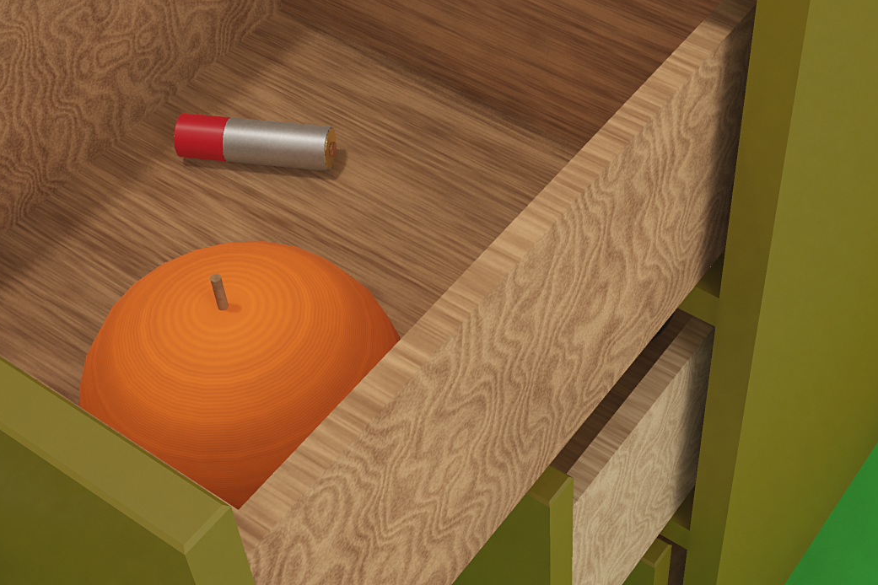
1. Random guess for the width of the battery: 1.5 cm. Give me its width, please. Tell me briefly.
That'd be about 1.4 cm.
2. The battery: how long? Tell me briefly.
I'd put the battery at 5.2 cm.
